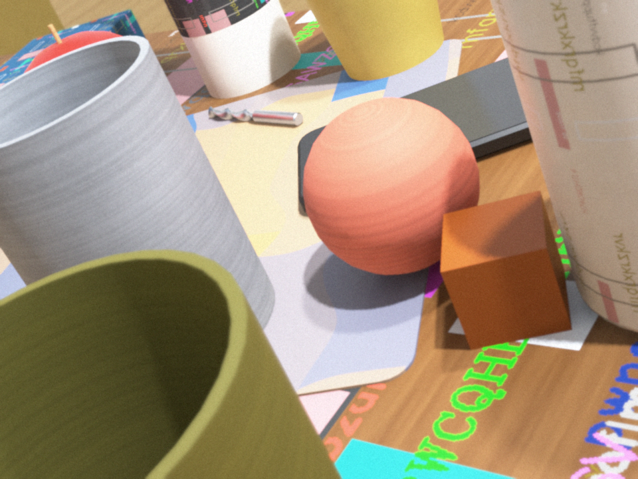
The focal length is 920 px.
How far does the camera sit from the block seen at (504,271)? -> 10.2 inches
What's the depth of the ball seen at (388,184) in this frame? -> 11.1 inches
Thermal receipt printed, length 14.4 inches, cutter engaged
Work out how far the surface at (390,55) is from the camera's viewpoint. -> 18.2 inches
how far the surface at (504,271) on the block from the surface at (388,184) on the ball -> 1.8 inches
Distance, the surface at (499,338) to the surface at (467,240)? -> 1.2 inches
